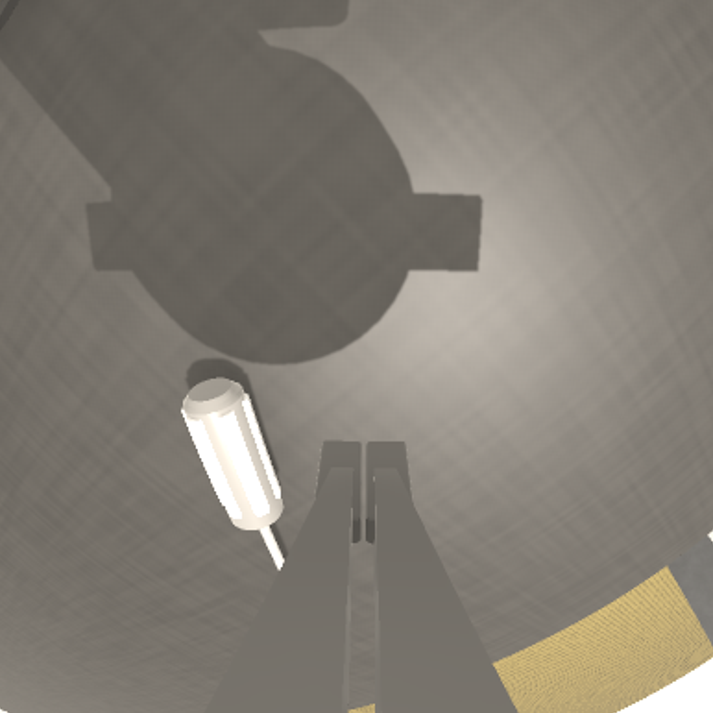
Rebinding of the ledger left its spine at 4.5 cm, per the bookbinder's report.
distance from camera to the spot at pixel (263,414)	15.6 cm
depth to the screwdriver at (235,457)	13.9 cm
